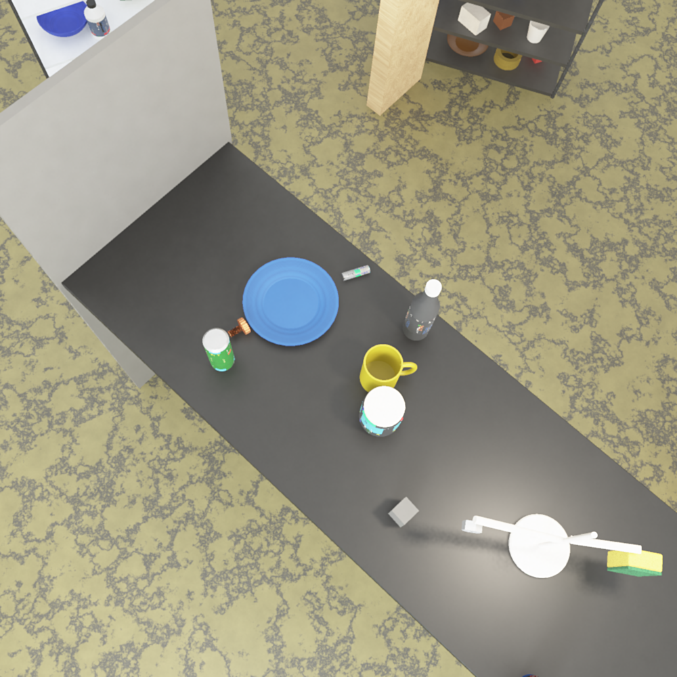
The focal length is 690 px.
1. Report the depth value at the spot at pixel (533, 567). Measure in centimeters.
about 140 centimetres
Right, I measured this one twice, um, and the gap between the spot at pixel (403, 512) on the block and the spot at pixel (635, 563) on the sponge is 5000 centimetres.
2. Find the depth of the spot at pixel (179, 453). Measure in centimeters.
about 230 centimetres
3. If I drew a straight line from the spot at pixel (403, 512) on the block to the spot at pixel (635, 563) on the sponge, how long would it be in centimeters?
About 43 centimetres, going by the photo. Is 5000 centimetres a typo?
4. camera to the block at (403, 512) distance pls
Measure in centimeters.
about 138 centimetres
